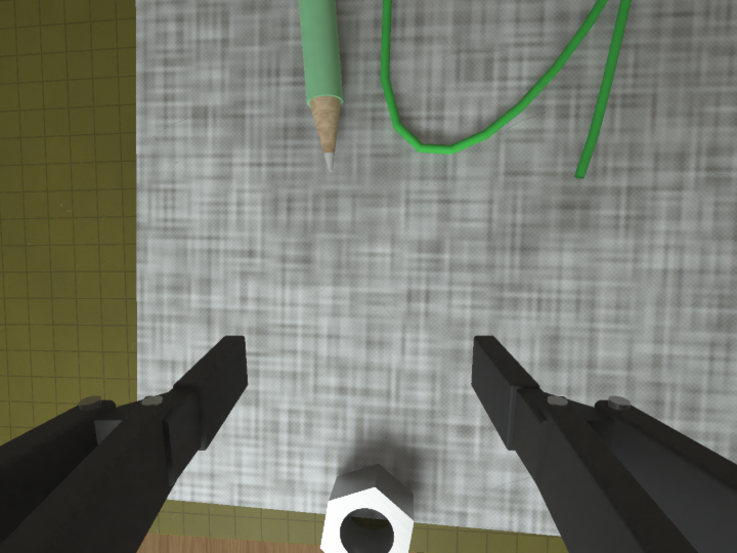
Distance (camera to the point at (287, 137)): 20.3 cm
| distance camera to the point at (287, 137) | 20.3 cm. |
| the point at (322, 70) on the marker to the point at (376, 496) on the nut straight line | 20.1 cm. |
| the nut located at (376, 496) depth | 18.4 cm. |
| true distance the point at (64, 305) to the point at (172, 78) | 14.1 cm. |
